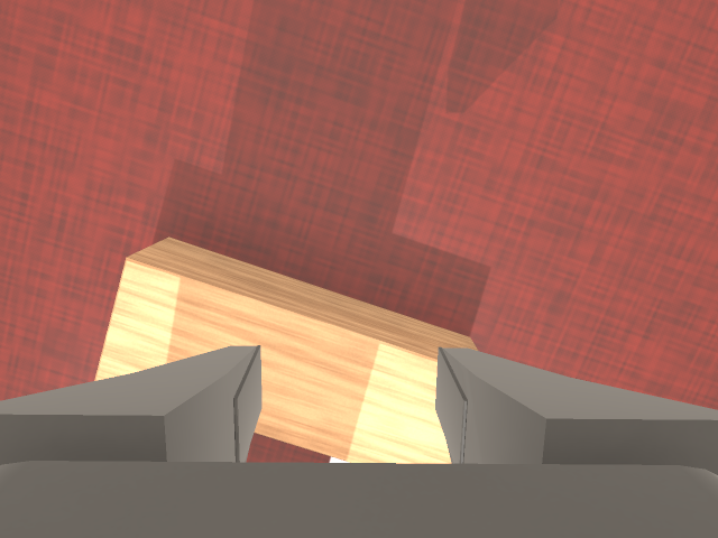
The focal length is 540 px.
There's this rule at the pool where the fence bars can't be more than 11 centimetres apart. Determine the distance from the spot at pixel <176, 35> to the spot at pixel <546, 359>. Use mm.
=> 210 mm
